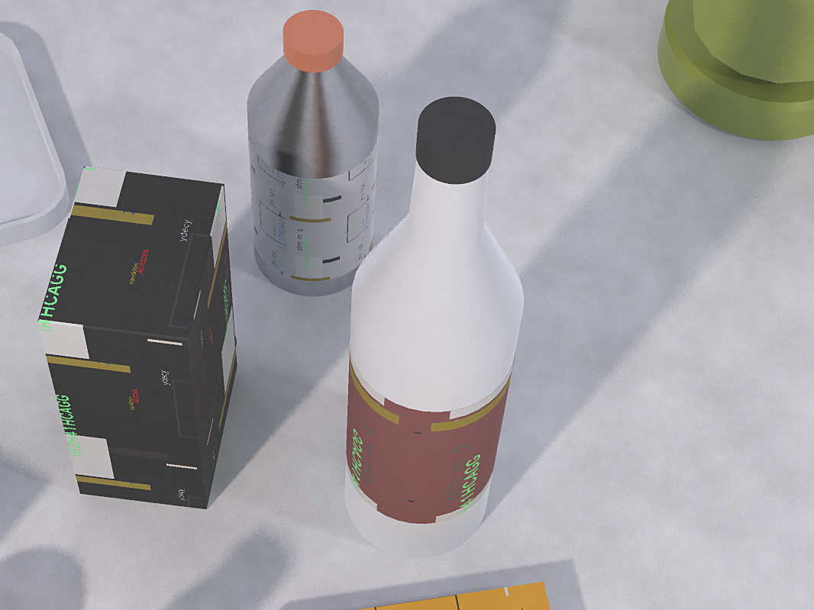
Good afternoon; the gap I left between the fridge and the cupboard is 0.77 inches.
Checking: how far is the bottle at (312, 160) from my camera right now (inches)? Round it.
33 inches.

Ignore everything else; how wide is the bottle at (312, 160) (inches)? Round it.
3 inches.

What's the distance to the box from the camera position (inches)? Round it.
29 inches.

